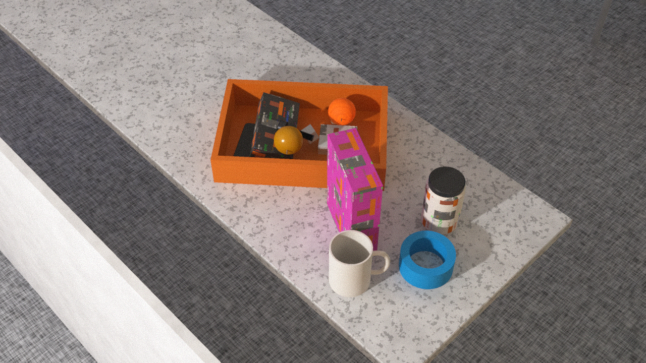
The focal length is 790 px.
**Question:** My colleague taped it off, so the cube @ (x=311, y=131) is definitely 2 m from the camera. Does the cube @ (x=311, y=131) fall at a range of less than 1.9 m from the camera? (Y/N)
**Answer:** N.

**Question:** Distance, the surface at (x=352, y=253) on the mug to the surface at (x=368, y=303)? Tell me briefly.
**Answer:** I get 0.12 m.

